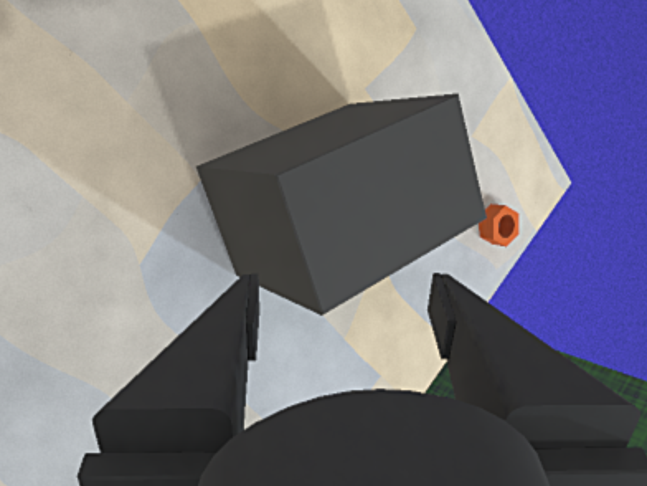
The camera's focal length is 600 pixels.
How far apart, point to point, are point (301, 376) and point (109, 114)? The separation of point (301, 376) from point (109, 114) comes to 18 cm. 18 cm
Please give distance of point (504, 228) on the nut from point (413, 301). Approx. 8.8 cm
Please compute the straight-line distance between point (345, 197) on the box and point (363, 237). Approx. 2 cm
